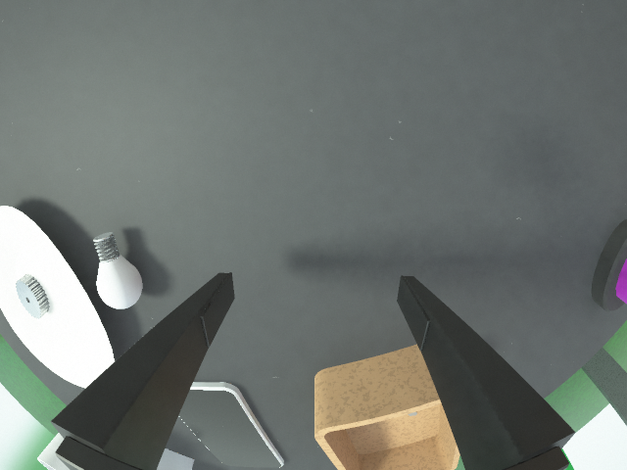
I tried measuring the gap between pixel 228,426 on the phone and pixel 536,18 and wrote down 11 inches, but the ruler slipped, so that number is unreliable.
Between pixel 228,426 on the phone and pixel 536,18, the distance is 15.1 inches.
